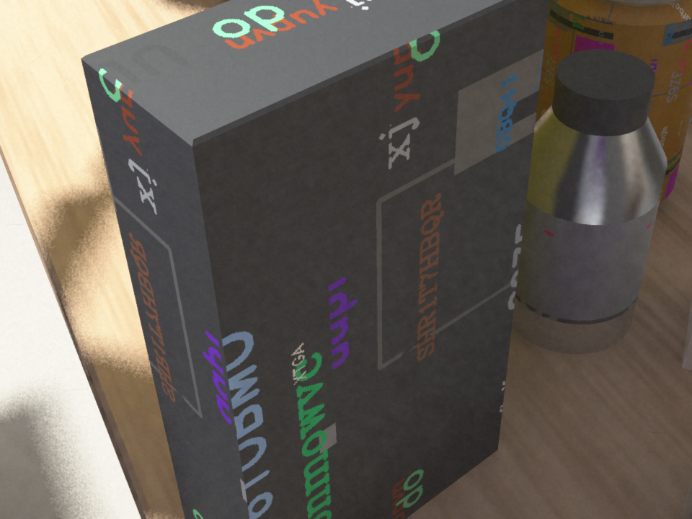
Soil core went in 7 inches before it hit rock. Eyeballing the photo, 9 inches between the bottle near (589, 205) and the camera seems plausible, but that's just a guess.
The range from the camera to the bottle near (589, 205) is 12 inches.
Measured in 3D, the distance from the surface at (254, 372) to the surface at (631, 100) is 6 inches.
